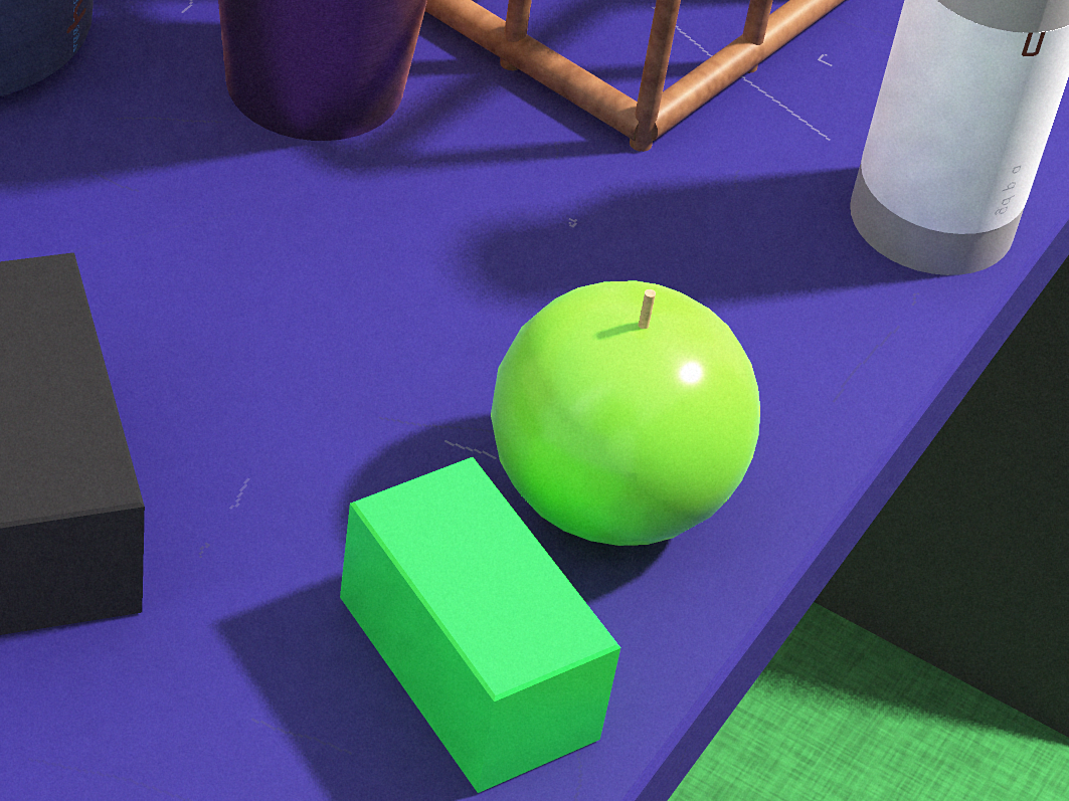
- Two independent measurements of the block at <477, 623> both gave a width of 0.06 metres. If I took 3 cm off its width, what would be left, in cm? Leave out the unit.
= 3
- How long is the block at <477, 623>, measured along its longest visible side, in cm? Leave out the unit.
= 9.4
